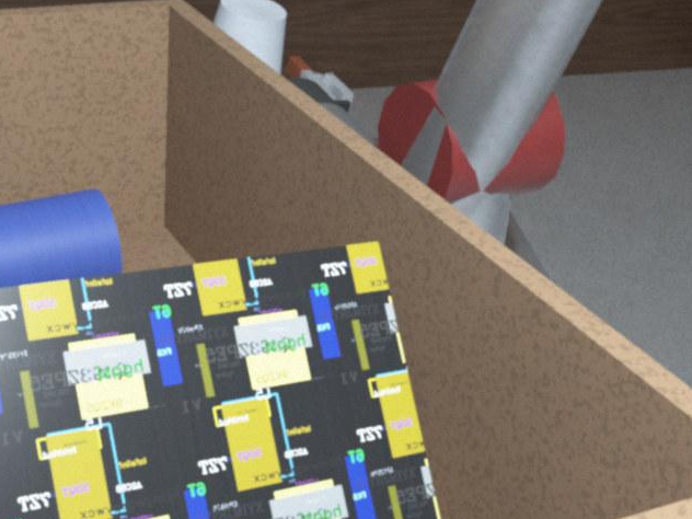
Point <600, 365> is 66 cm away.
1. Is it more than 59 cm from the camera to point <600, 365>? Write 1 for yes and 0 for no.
1
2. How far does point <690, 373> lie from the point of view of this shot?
319 cm
